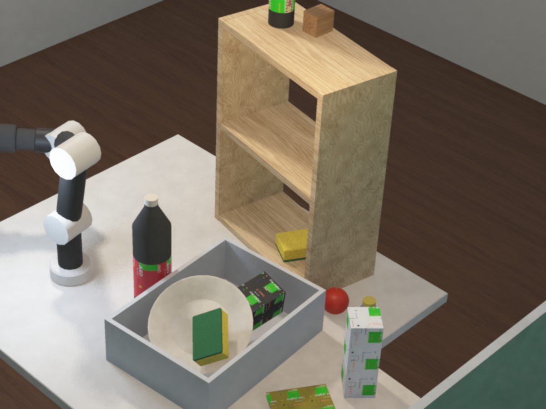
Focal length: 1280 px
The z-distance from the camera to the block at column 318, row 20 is 9.4 ft.
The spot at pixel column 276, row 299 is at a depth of 9.3 ft.
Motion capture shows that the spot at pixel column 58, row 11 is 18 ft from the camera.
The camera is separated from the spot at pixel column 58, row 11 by 18 ft.
